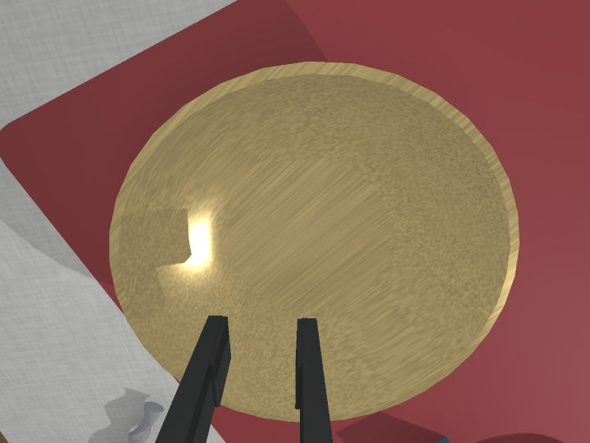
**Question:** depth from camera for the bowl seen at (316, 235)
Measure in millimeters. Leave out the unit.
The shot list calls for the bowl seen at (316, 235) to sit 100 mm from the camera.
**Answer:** 141

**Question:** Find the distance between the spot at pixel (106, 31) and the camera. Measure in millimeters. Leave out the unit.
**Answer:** 114

